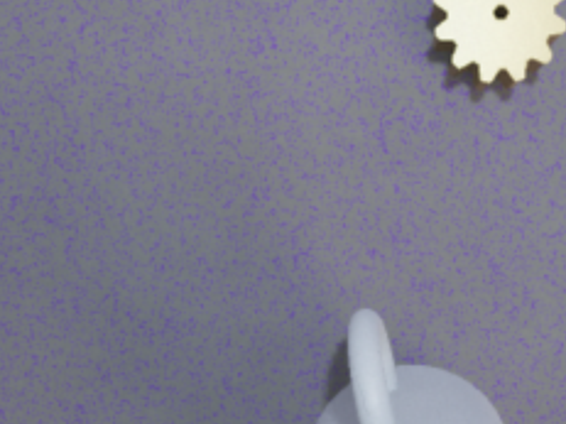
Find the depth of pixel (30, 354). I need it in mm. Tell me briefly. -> Approximately 271 mm.
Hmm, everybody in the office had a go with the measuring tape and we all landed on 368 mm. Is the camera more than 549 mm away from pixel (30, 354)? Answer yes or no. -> no
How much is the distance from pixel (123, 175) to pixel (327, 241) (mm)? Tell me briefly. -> Straight line: 116 mm.
